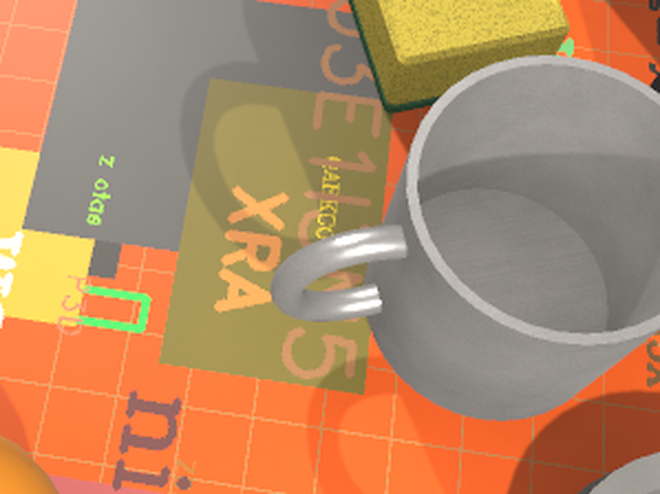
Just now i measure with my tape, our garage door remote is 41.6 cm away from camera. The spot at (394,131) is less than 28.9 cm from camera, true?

no

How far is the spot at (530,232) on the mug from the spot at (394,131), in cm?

I'd say 6.2 cm.

